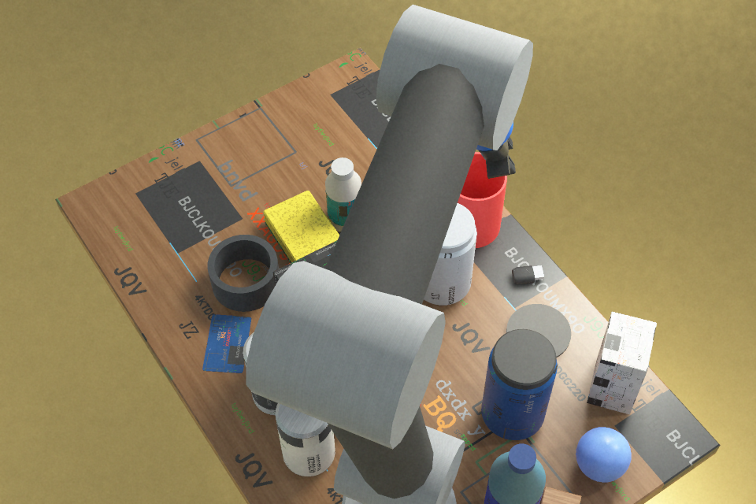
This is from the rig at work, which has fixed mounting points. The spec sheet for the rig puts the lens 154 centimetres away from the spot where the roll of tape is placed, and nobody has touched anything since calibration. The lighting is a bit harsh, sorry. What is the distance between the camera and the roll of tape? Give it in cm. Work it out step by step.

Distance ≈ 154.0 cm, as given
So the depth is 154.0 cm.
